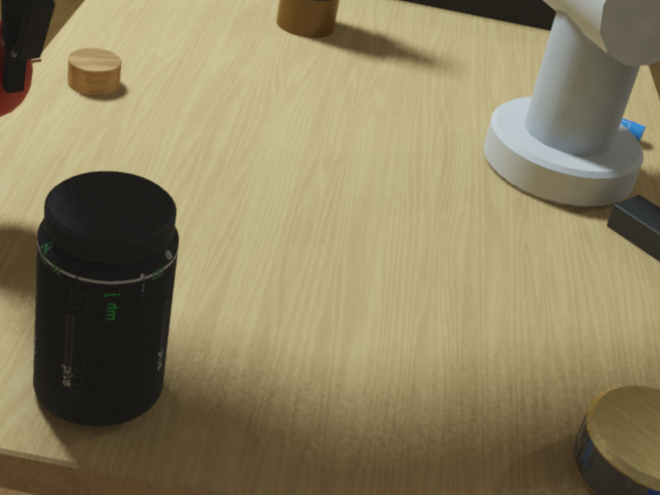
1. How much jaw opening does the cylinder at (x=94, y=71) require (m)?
0.043 meters
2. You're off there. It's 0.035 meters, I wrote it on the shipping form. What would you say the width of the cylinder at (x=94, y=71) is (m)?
0.035 meters
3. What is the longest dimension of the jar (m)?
0.114 meters
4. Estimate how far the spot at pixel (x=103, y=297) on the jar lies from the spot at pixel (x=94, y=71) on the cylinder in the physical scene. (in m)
0.321 meters
